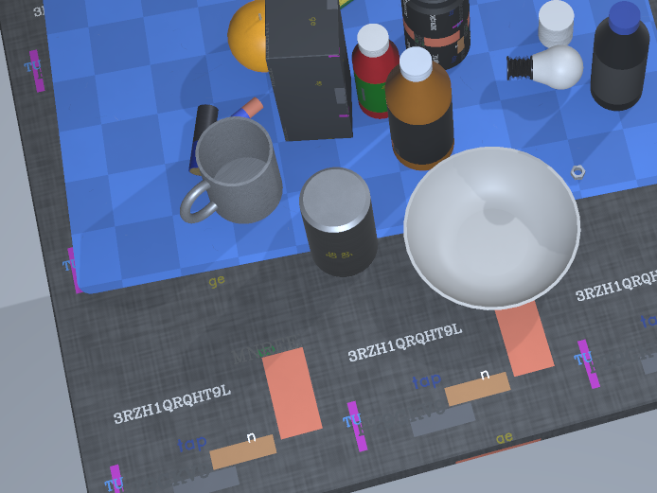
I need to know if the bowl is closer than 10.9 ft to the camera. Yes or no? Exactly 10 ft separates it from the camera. yes
